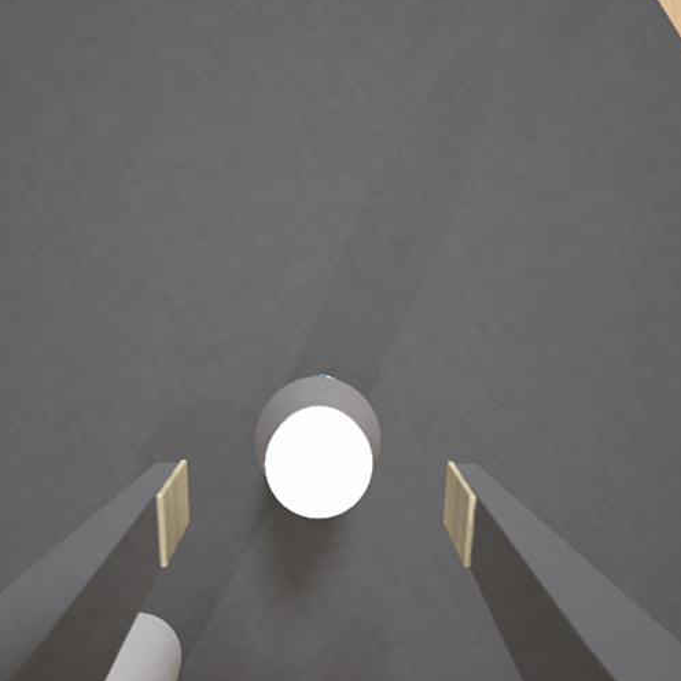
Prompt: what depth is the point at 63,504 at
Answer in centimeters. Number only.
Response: 25.9

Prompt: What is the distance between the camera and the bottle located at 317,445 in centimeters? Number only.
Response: 12.7

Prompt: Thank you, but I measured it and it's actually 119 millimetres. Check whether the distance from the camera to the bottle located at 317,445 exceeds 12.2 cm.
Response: no

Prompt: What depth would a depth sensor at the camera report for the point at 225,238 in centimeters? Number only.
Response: 25.8

